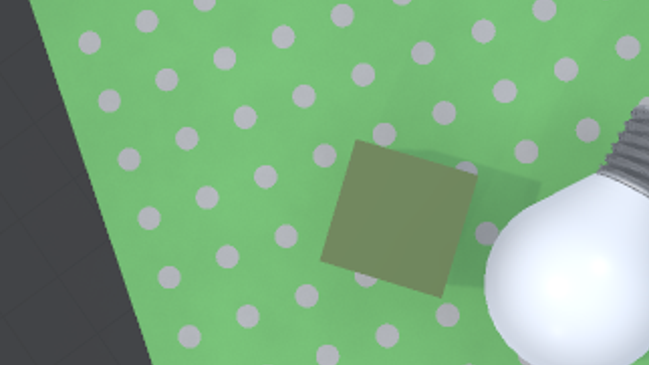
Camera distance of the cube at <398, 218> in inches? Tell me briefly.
The cube at <398, 218> sits 9 inches from the camera.
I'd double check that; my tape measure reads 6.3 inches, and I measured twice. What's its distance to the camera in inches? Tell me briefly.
In camera coordinates, the cube at <398, 218> has a depth of 6.3 inches.
